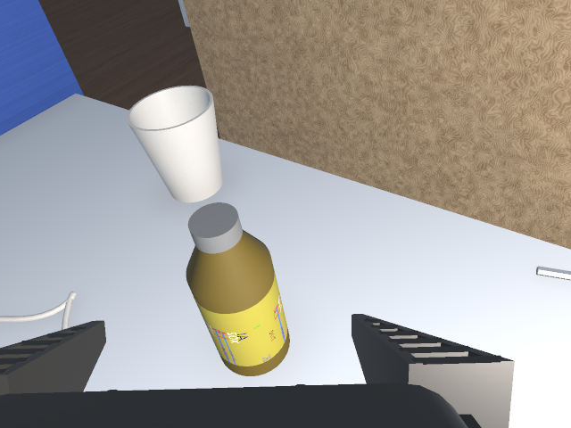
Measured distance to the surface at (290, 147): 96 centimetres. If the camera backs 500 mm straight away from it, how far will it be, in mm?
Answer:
1460 mm
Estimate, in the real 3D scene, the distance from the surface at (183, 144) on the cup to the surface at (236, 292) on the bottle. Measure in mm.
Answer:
206 mm
